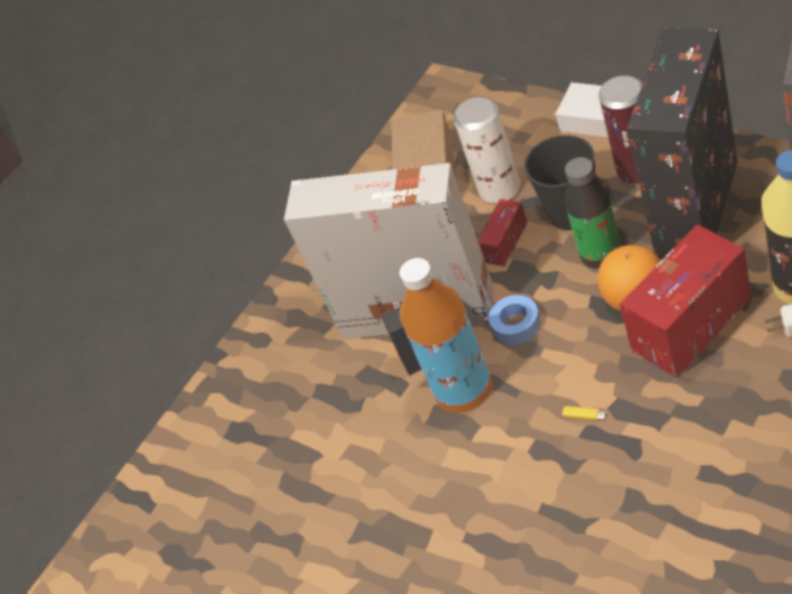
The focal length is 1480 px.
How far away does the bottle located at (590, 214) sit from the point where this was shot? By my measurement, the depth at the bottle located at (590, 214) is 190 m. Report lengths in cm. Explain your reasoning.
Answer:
190 m can't be right, so I'll go by the picture.
Real span: about 4.8 cm
Opposite edges: (570, 217), (611, 207)
Span in pixels = sqrt((611 - 570)^2 + (217 - 207)^2) = 42 px
Depth = focal length * real span / span in pixels = 1480 * 4.8 / 42 = 169.1 cm
